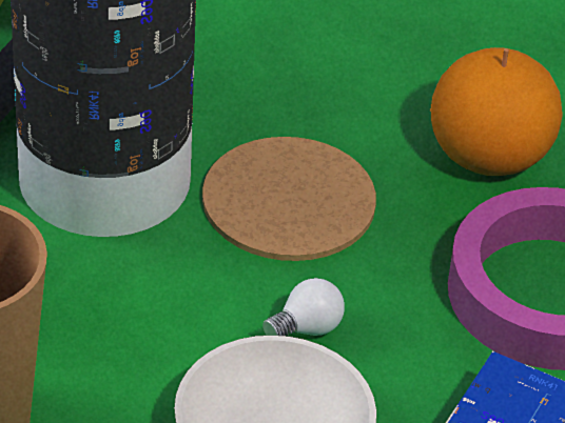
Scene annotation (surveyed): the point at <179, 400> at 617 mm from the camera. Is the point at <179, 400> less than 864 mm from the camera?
yep
